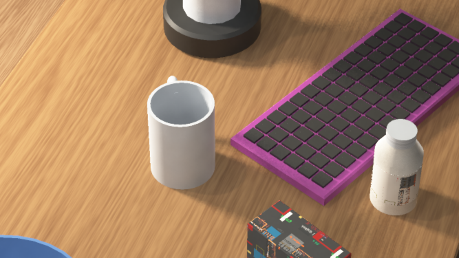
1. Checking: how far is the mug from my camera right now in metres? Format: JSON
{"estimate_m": 1.3}
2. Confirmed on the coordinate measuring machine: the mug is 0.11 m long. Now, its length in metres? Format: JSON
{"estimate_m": 0.11}
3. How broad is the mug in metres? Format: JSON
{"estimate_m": 0.07}
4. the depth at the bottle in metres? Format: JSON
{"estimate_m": 1.23}
